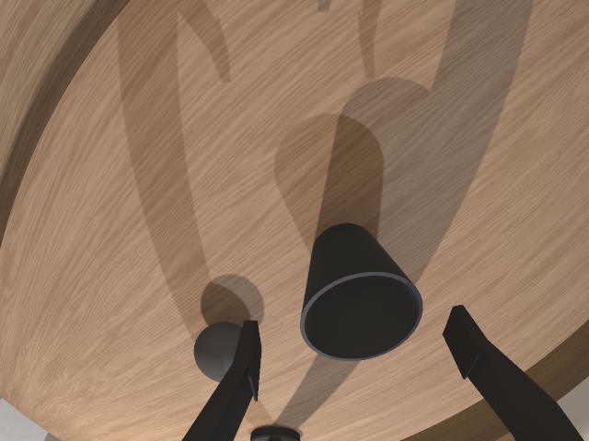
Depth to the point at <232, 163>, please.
24.4cm
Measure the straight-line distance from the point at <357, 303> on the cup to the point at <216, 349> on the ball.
14cm
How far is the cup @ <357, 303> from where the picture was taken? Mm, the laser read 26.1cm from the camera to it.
26.1cm
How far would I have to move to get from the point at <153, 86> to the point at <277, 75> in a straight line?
10.2cm
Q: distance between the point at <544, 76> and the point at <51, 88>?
79cm
